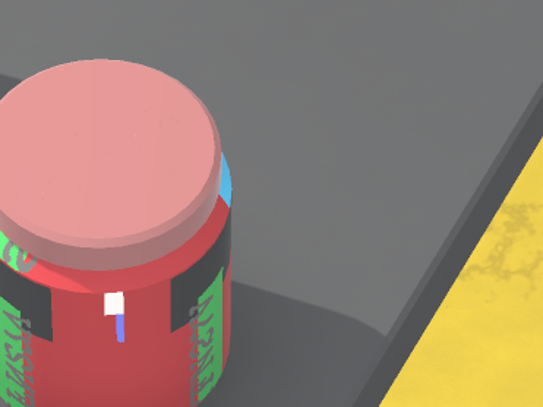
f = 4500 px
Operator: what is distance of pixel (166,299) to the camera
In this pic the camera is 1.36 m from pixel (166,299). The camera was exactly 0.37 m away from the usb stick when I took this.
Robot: 1.36 m.
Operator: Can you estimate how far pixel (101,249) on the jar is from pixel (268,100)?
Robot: Around 0.18 m.
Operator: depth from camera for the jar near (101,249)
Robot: Around 1.34 m.
